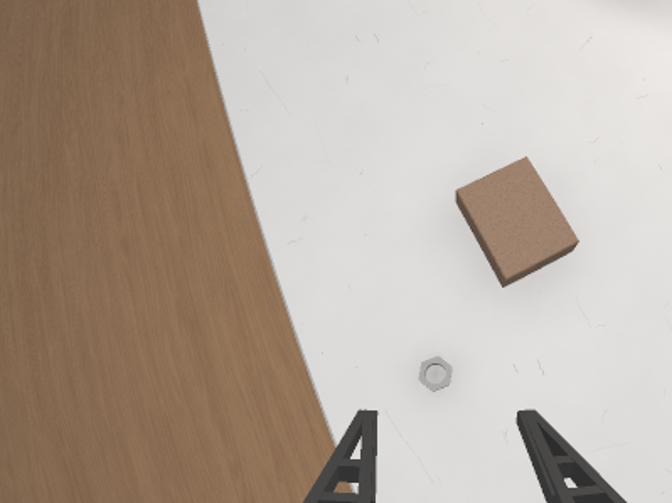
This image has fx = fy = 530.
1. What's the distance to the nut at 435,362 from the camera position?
31.8cm
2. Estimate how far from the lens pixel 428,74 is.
39.2cm
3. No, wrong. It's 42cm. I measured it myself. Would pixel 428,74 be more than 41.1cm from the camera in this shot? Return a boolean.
True
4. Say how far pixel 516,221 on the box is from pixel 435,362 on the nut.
10.8cm
